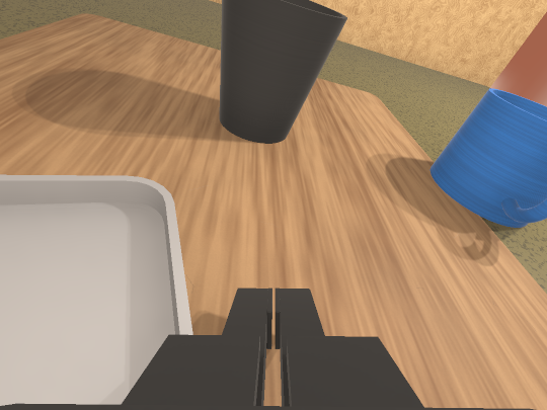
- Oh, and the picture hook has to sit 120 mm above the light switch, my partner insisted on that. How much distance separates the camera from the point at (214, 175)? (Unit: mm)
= 182
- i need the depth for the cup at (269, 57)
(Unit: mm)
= 177
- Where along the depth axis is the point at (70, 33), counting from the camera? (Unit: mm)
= 289
